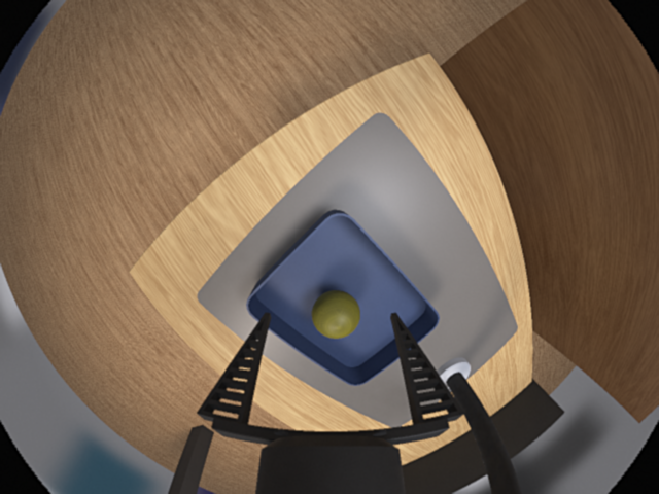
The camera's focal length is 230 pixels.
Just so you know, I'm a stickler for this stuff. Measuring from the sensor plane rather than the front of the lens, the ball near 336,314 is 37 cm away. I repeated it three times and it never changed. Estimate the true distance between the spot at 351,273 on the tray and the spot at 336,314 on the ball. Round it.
10 cm

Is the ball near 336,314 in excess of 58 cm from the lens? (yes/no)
No.

